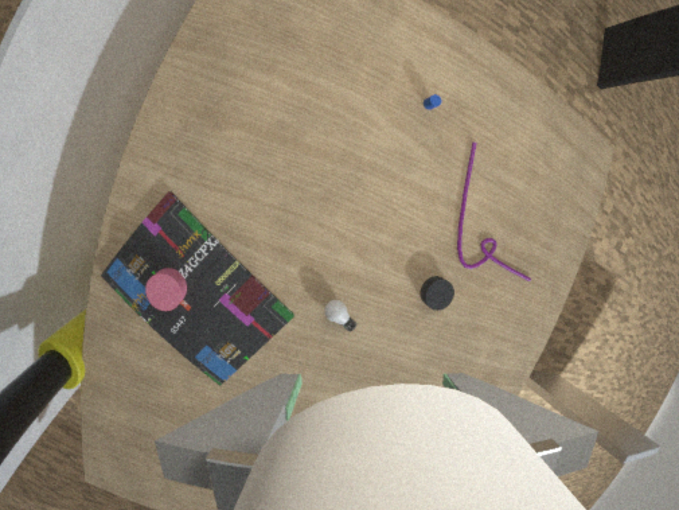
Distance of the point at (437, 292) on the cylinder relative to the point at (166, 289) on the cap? They're about 36.7 cm apart.
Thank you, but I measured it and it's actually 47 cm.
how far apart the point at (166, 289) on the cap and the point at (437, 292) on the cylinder 47 cm, as you mentioned.
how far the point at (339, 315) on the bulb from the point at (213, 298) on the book 21.7 cm
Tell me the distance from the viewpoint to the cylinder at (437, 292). It's 60.1 cm away.
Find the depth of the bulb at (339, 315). It's 56.3 cm away.
